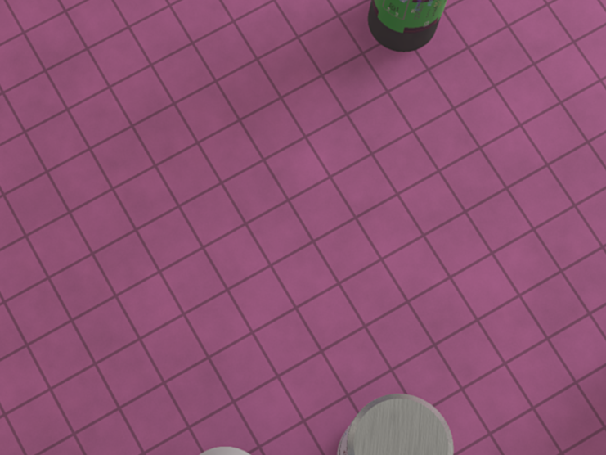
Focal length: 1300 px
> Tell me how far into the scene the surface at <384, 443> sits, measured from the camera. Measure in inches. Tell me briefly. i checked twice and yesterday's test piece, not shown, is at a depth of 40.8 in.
The camera is 36 in from the surface at <384, 443>.
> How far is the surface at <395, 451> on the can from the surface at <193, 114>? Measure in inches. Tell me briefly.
Just about 13.4 in.
